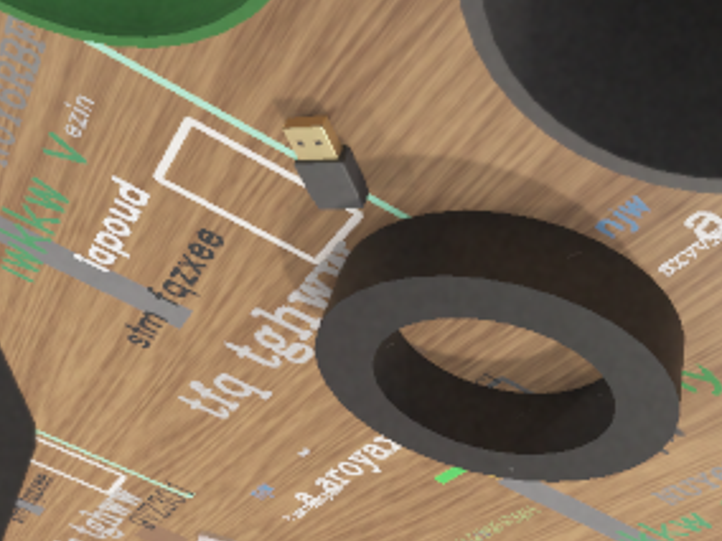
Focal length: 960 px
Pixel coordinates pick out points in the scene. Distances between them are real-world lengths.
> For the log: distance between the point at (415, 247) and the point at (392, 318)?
about 0.9 in
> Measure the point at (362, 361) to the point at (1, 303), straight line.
about 6.5 in
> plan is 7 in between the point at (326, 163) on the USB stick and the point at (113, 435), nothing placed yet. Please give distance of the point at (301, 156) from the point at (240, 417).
about 7.1 in
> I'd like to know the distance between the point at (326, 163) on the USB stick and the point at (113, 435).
about 9.9 in
